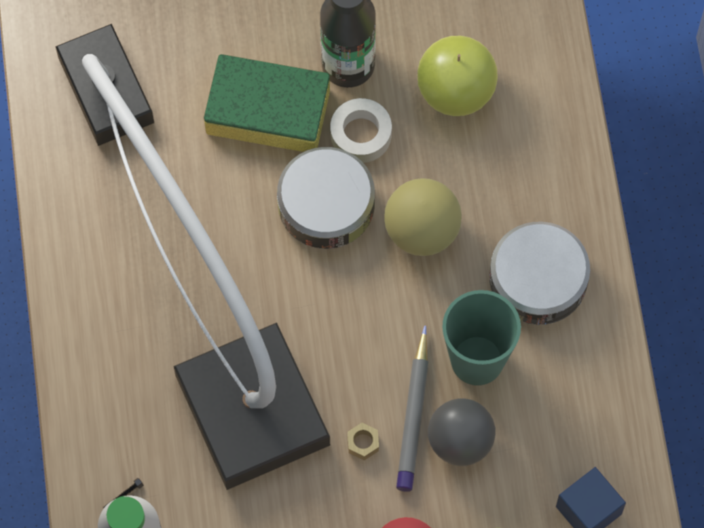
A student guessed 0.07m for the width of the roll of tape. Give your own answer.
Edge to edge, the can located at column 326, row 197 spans 0.08m.
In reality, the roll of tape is 0.06m wide.
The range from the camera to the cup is 2.28m.
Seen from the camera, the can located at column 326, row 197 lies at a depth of 2.29m.
